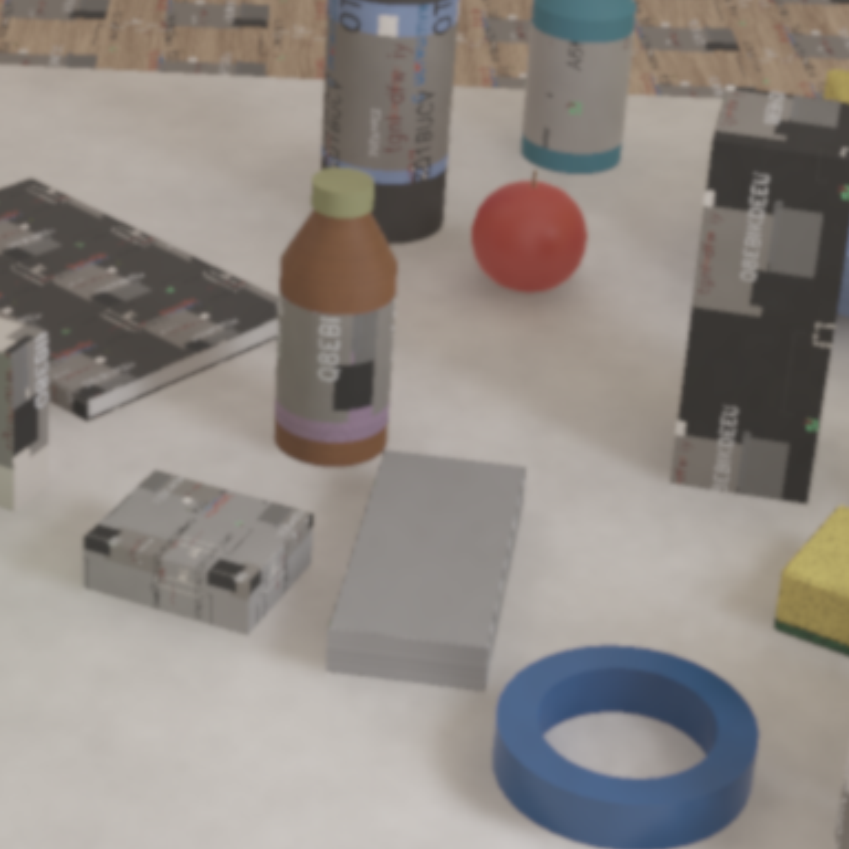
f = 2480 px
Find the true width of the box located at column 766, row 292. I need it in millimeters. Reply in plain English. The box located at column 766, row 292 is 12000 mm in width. 12000 mm can't be right. It looks like about 69 mm.
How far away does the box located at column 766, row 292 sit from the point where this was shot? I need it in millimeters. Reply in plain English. I'd say 1198 mm.
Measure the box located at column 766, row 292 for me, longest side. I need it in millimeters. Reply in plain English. It's about 201 mm long.
